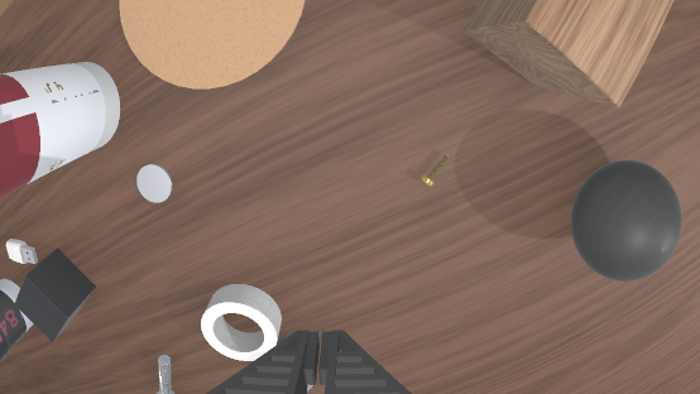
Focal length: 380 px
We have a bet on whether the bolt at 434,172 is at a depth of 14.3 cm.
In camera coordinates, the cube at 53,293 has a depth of 18.8 cm.
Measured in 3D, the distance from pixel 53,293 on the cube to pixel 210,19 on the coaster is 19.5 cm.
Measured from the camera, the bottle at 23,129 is 10.8 cm away.
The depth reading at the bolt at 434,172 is 19.1 cm.
